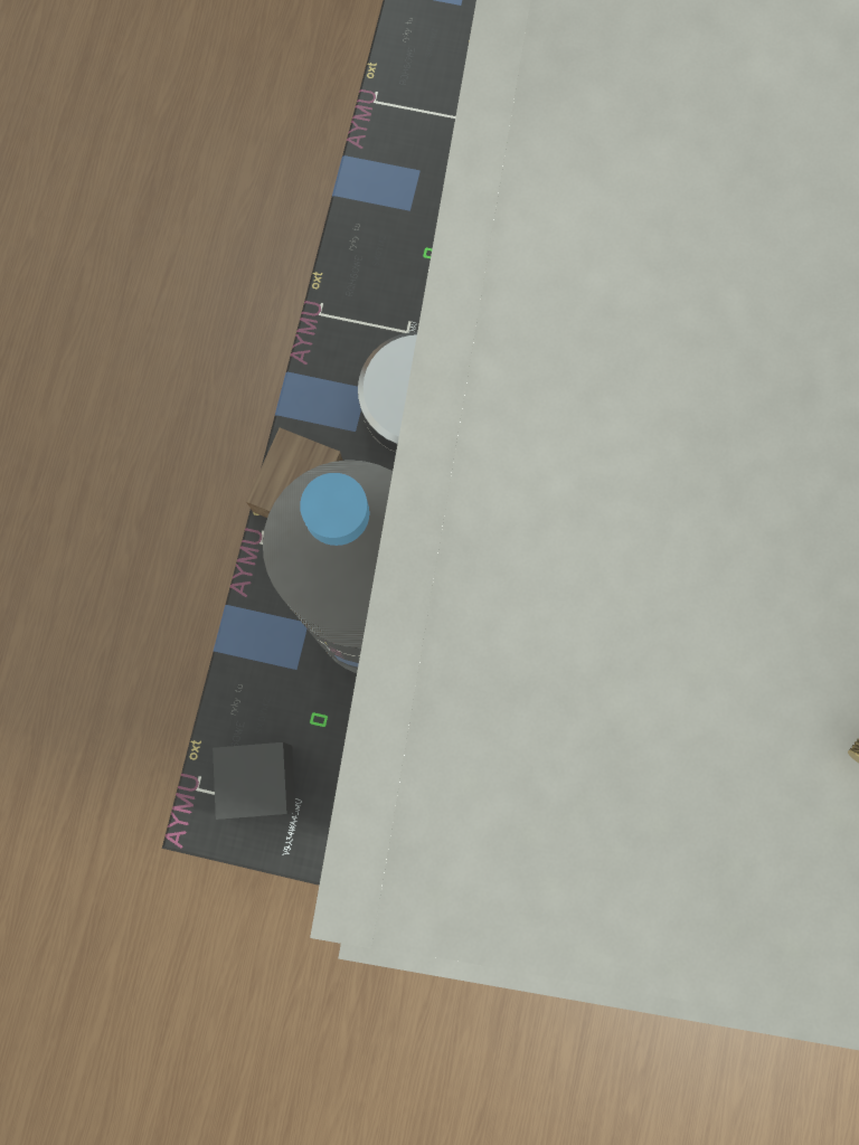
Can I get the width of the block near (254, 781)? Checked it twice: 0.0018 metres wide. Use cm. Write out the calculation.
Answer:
0.0018 metres can't be right, so I'll go by the picture.
Distance from the camera ~ 77.9 cm
Edge pixels: (214, 783), (293, 777)
Span in pixels = sqrt((293 - 214)**2 + (783 - 777)**2) = 79 px
Focal length ~ 1190 px
Actual span = distance from the camera * span in pixels / focal length = 77.9 * 79 / 1190 = 5.2 cm
